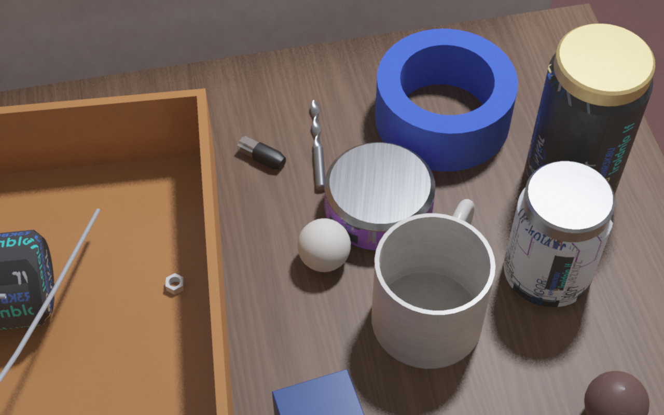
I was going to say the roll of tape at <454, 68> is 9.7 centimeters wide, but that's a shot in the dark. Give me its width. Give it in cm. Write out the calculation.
Distance from the camera ≈ 85.1 cm
Opposite edges: (376, 93), (513, 106)
Size in pixels = √((513 - 376)² + (106 - 93)²) = 138 px
Focal length ≈ 1080 px
Physical size = distance from the camera · size in pixels / focal length = 85.1 · 138 / 1080 = 10.9 cm
